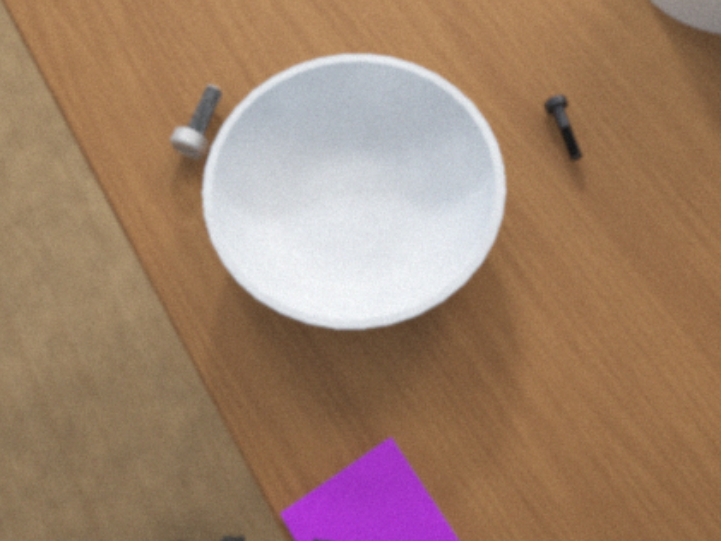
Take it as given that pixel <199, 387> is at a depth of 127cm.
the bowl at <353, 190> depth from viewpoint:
28.1cm
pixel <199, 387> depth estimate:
127cm
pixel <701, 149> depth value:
28.7cm
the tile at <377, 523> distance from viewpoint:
23.8cm
